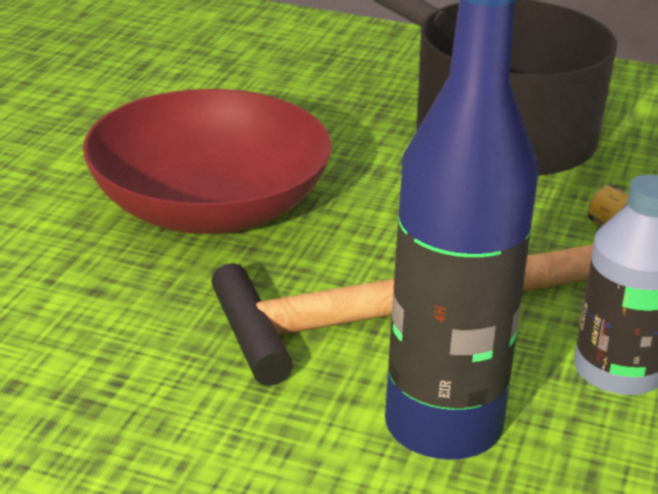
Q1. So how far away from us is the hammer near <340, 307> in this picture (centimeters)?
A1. 86.1 cm

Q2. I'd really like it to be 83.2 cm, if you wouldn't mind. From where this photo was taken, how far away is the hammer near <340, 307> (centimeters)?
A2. 86.1 cm

